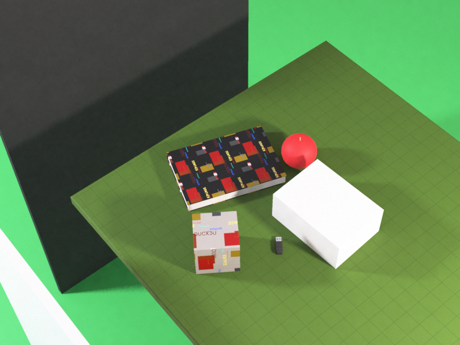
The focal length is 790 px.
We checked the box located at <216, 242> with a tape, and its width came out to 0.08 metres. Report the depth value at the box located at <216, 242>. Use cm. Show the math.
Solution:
Physical size: about 8.0 cm (your figure)
Opposite edges: (193, 244), (239, 240)
Size in the image = sqrt((239 - 193)^2 + (244 - 240)^2) = 46 px
Depth = focal length * physical size / size in the image = 790 * 8.0 / 46 = 137.4 cm
